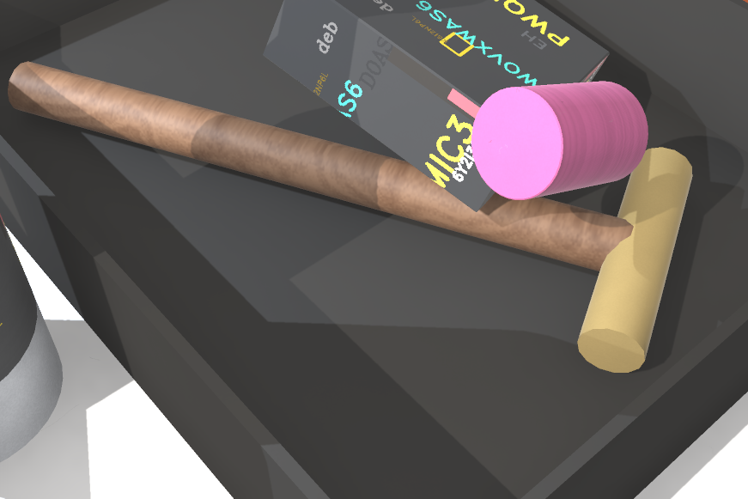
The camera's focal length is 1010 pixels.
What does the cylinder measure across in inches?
1.5

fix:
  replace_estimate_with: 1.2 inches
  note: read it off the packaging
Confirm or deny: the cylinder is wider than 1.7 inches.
No.

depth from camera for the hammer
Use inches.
13.8

